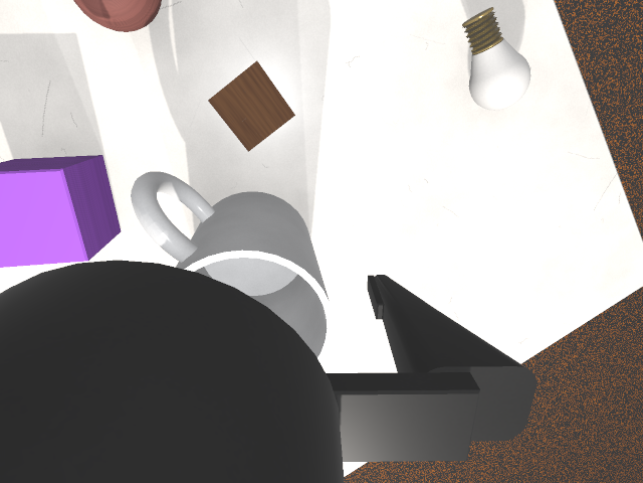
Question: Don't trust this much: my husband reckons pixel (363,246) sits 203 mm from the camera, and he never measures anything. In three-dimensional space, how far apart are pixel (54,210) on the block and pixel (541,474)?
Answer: Roughly 2053 mm in a straight line.

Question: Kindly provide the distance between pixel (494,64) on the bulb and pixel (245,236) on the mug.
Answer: I get 160 mm.

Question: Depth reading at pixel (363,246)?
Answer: 254 mm, roughly.

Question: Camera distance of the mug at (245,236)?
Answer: I'd say 155 mm.

